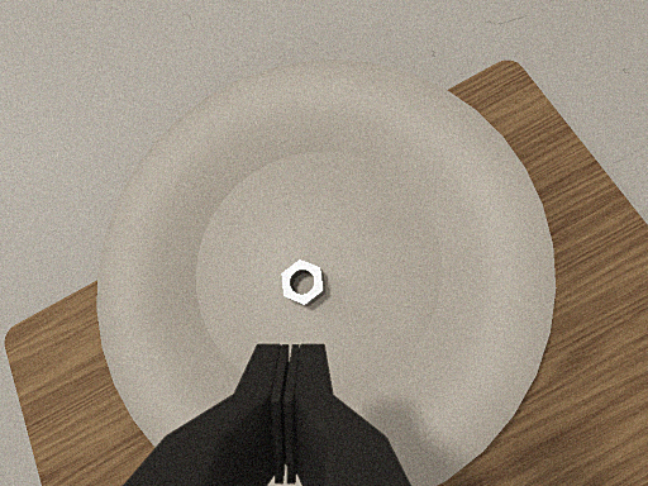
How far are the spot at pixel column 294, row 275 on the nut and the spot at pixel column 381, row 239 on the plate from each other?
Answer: about 47 mm
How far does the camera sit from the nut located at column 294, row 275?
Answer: about 226 mm
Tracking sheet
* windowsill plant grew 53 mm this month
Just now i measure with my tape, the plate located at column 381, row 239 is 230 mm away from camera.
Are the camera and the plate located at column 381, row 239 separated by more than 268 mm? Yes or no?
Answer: no
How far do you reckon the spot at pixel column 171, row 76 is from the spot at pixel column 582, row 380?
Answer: about 280 mm
